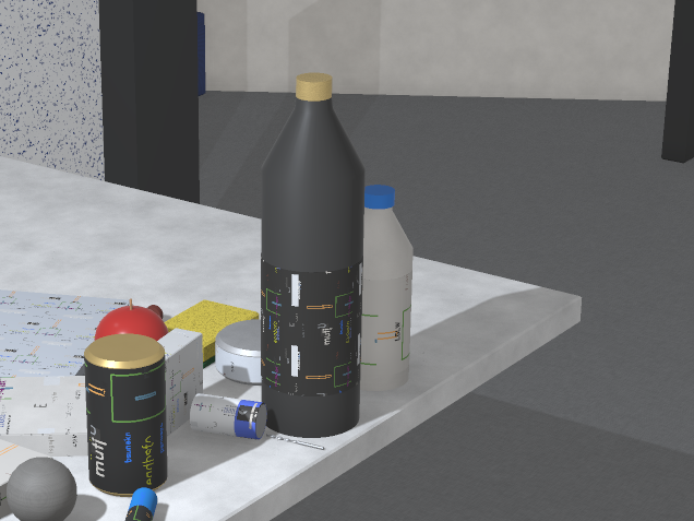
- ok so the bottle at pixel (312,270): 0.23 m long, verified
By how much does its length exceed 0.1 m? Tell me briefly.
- It works out to 0.13 m.
